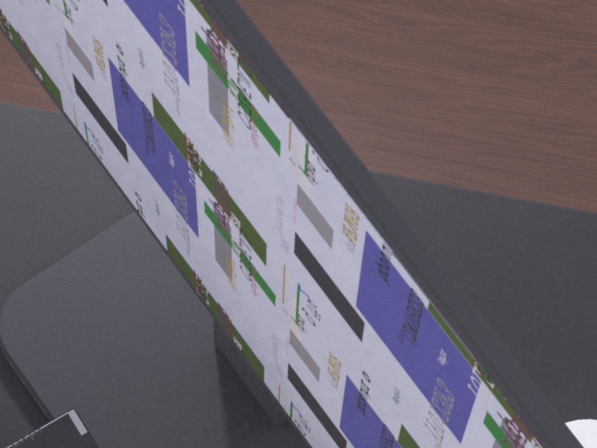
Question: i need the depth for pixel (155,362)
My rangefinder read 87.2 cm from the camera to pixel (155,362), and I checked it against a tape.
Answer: 87.2 cm.

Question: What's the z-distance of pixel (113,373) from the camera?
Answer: 87 cm.

